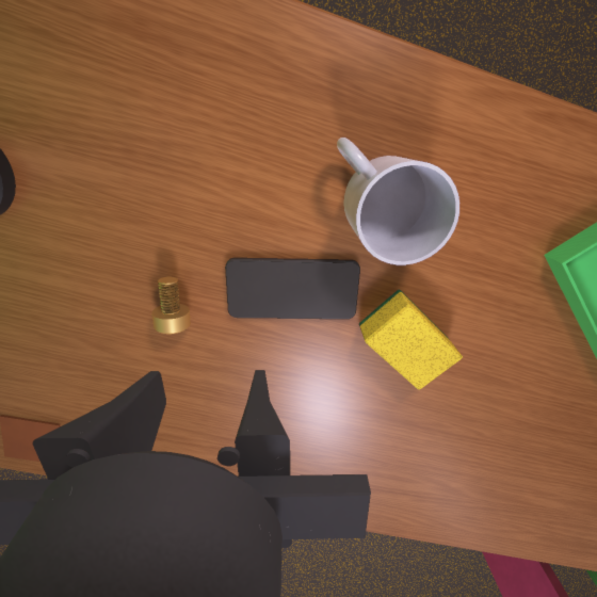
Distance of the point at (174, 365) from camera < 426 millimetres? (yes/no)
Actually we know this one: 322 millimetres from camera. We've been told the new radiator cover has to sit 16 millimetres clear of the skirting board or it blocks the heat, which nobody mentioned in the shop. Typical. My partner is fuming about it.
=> yes
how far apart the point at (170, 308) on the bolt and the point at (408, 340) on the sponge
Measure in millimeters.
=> 186 millimetres
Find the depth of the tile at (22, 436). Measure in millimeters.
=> 350 millimetres
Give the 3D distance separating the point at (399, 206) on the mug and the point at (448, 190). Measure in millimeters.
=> 51 millimetres
